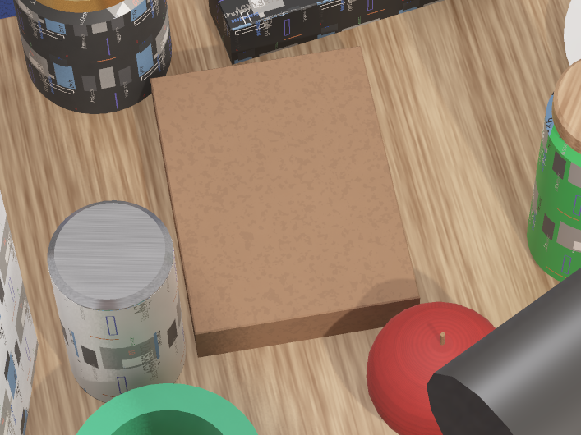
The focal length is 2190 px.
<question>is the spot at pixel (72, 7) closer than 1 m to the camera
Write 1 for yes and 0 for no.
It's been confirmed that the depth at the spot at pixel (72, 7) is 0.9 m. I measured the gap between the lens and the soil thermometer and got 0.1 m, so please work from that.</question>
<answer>1</answer>
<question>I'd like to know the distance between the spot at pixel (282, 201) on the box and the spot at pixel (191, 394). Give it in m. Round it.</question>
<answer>0.1 m</answer>
